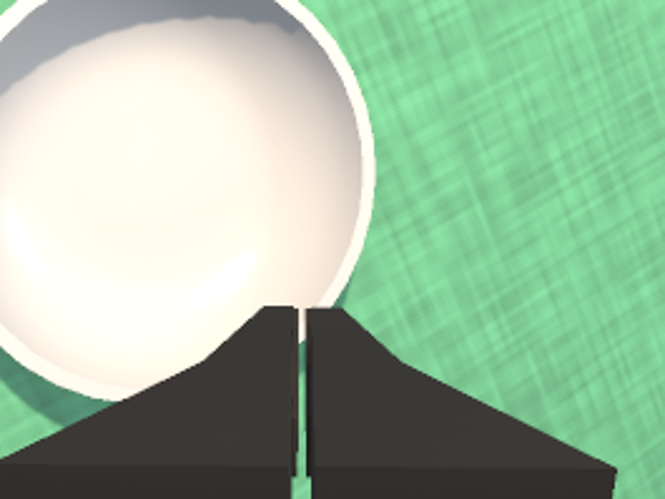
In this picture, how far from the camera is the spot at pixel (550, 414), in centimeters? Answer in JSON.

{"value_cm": 26.3}

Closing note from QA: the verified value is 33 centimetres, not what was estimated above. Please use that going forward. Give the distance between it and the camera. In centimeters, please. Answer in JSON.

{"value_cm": 33}

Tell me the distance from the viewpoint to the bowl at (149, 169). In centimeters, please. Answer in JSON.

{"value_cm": 25}

